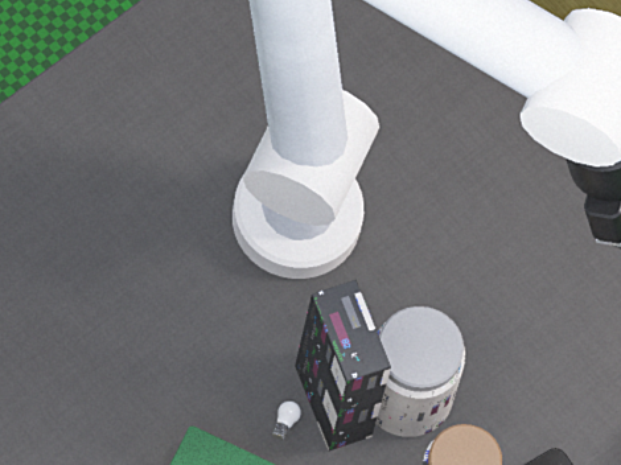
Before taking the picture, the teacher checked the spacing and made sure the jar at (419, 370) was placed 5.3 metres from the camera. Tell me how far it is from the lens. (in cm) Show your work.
Depth ≈ 530.0 cm (from the question)
So the depth is 530.0 cm.
